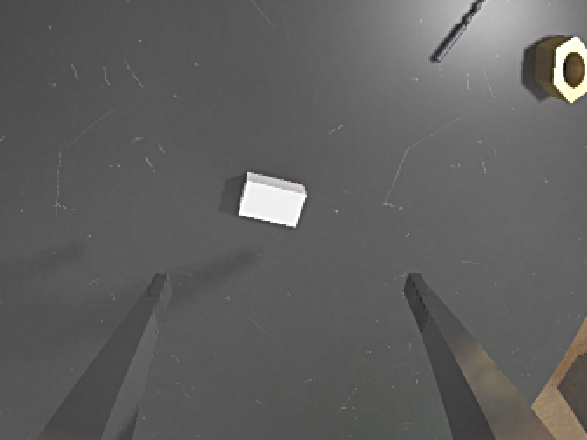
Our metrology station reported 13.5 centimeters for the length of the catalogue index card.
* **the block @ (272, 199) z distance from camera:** 21.4 centimeters
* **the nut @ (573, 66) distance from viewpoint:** 19.9 centimeters
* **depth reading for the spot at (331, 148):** 21.9 centimeters
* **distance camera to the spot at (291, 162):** 22.1 centimeters
